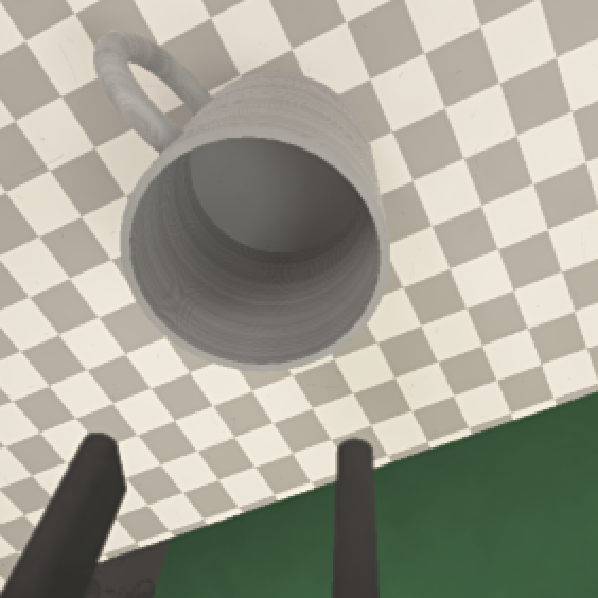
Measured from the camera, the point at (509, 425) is 30 in away.
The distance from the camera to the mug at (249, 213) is 11 in.
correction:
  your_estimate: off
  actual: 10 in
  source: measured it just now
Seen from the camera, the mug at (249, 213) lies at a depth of 10 in.
